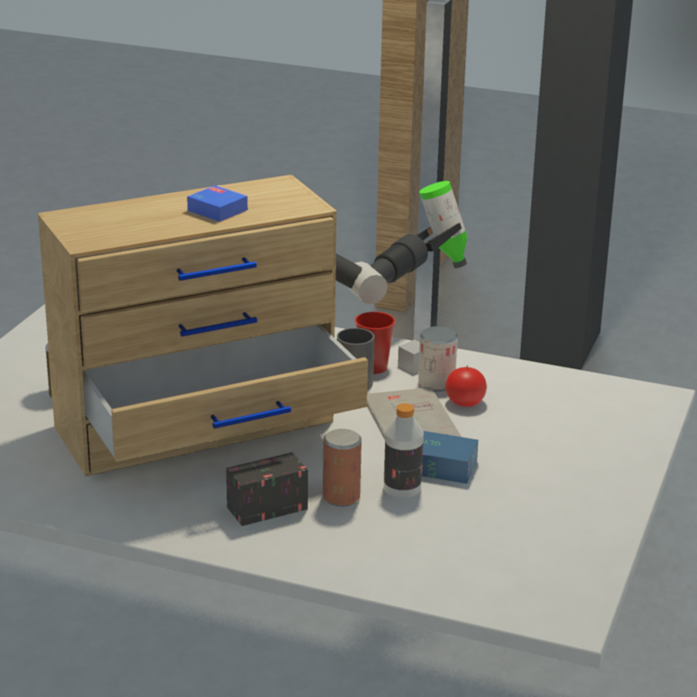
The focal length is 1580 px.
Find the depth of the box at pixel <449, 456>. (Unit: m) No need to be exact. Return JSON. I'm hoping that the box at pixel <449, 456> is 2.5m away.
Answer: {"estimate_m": 2.8}
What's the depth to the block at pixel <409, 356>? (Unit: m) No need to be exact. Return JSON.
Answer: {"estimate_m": 3.2}
